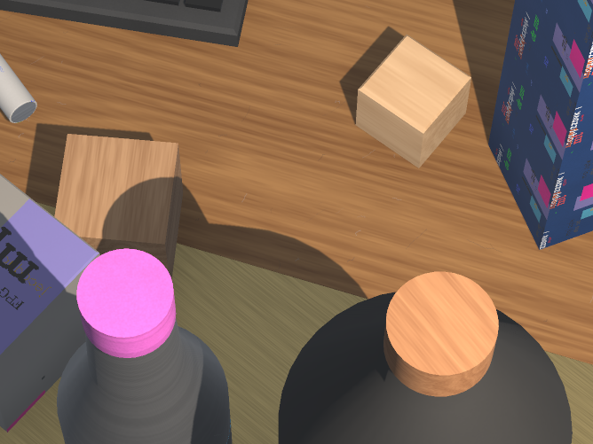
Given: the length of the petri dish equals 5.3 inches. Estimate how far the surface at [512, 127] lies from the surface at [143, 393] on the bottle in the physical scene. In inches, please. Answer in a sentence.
My estimate is 10.3 inches.
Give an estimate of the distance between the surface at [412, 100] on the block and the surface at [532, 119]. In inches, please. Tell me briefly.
2.6 inches
